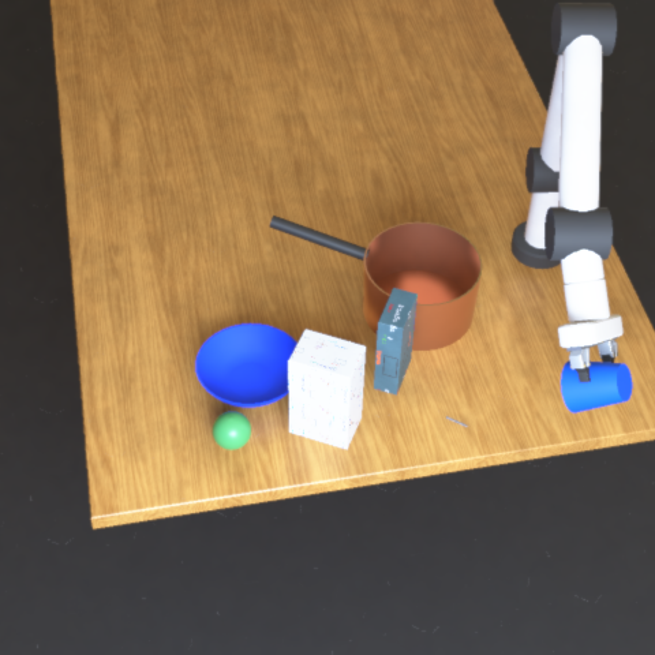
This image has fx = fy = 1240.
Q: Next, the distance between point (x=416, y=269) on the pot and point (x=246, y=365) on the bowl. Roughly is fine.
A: About 37 centimeters.
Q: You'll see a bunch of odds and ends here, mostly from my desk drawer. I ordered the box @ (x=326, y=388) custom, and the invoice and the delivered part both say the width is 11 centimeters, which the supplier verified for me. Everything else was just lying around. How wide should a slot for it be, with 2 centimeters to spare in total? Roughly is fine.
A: Going by the figure you gave, it's 13 centimeters.
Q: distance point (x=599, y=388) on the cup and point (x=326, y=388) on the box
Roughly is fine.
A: 40 centimeters
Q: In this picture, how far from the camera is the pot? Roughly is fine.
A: The depth is 222 centimeters.
